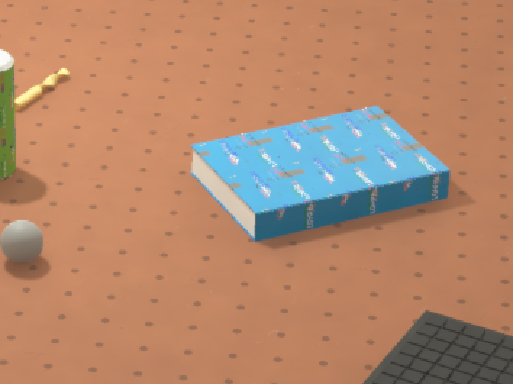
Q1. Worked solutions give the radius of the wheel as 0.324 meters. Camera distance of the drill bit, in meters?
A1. 2.58

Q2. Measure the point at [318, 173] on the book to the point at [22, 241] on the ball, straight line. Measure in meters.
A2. 0.33

